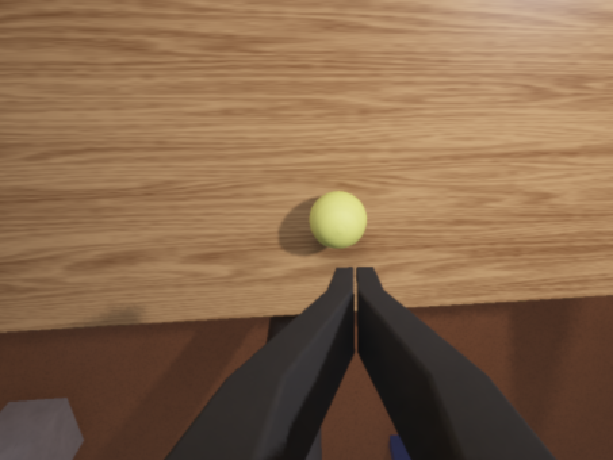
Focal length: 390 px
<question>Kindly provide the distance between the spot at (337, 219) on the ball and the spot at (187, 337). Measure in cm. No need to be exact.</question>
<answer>117</answer>
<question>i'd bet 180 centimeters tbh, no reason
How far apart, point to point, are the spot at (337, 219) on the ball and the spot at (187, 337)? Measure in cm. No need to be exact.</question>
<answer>117</answer>
